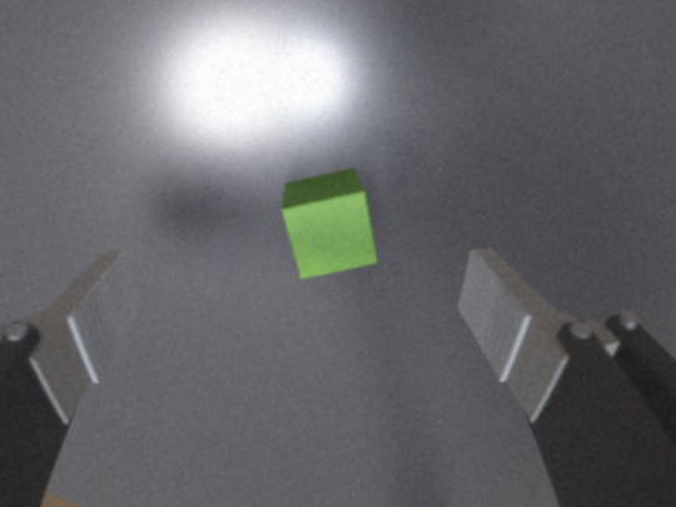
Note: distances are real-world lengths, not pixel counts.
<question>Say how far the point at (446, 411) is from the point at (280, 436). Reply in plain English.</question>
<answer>Around 3.9 inches.</answer>
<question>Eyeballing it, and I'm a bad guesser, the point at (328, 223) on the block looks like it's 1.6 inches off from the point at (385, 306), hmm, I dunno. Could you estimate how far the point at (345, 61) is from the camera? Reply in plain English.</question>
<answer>That's 4.5 inches.</answer>
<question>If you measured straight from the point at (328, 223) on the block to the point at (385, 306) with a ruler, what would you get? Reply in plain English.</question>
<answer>2.6 inches or so.</answer>
